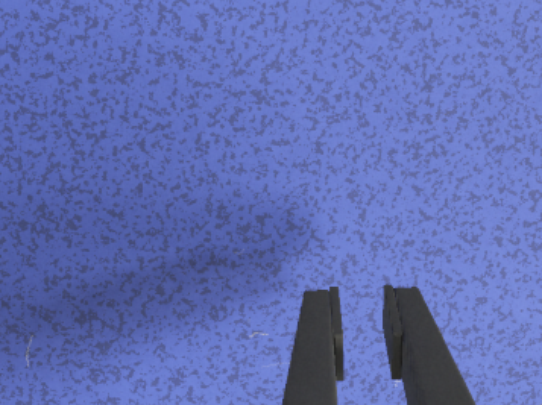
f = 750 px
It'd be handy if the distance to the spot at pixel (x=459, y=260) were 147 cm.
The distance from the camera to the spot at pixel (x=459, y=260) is 17.6 cm.
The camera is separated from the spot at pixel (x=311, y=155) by 16.5 cm.
